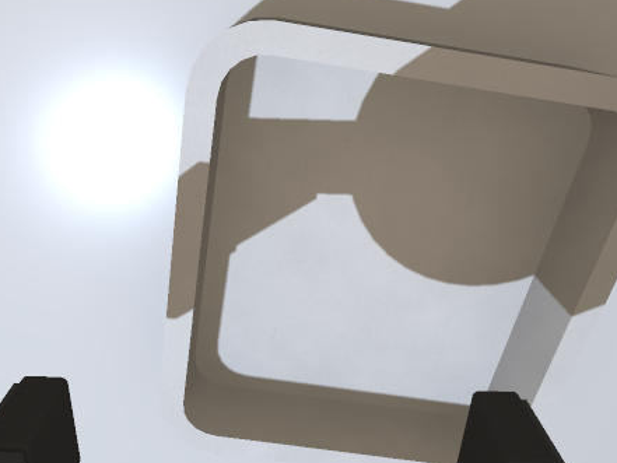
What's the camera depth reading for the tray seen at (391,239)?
About 15.9 cm.
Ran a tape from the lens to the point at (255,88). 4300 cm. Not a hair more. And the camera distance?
4300 cm can't be right. It looks like about 13.8 cm.
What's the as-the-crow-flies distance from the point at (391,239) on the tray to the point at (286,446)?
About 7.3 cm.
